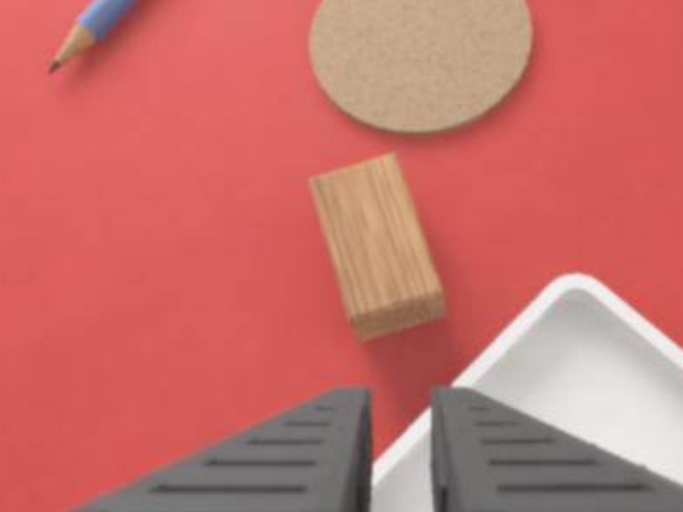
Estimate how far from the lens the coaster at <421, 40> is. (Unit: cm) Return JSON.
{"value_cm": 33.8}
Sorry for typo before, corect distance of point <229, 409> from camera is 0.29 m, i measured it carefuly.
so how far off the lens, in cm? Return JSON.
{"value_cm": 29}
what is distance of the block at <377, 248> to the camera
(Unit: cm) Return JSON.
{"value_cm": 27.4}
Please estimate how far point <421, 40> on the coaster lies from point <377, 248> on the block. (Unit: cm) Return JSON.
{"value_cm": 11.6}
